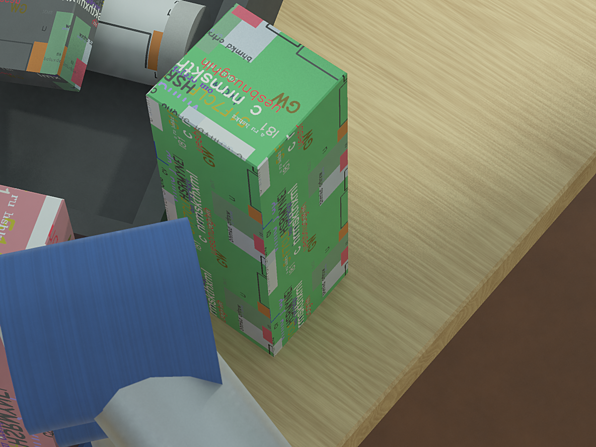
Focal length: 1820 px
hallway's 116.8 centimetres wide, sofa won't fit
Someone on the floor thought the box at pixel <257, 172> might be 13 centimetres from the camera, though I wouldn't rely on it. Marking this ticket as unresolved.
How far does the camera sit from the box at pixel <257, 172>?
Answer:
84.6 centimetres
